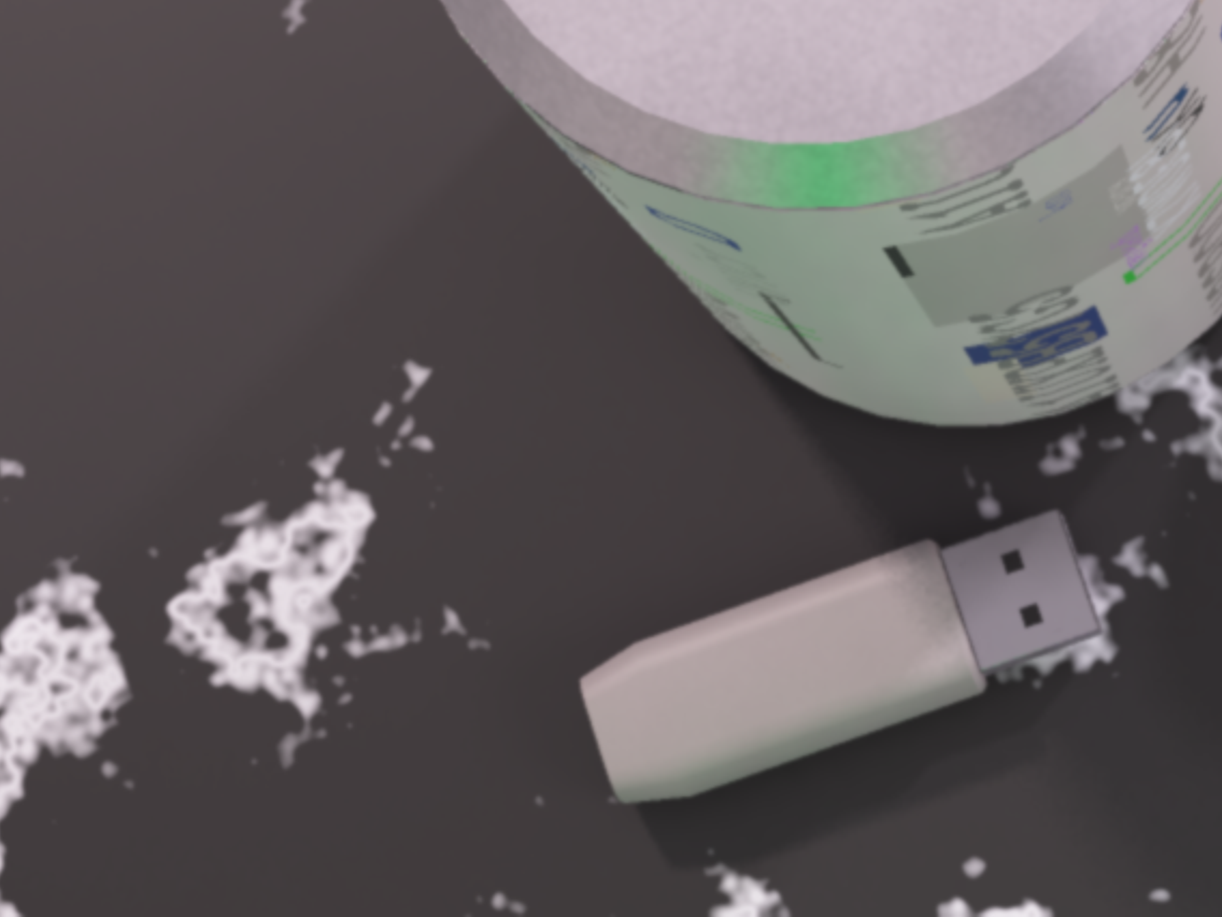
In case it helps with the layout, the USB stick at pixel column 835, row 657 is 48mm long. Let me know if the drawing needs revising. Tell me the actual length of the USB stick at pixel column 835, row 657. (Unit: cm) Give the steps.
Real span = 4.8 cm (from the question)
There's nothing to calculate: the length is 4.8 cm.
